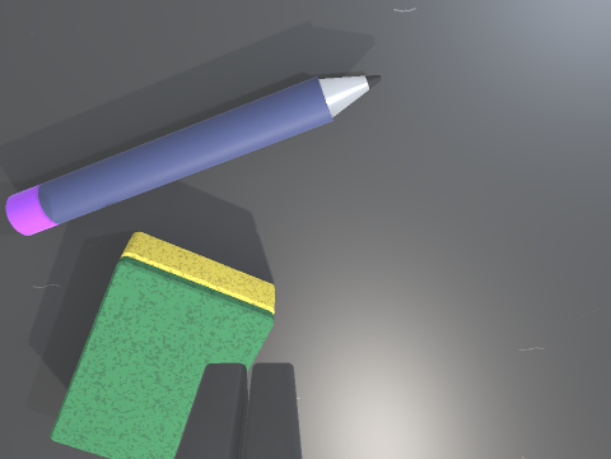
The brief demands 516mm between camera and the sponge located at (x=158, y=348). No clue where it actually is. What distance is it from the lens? 223mm.
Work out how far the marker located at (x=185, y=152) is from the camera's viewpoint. 201mm.
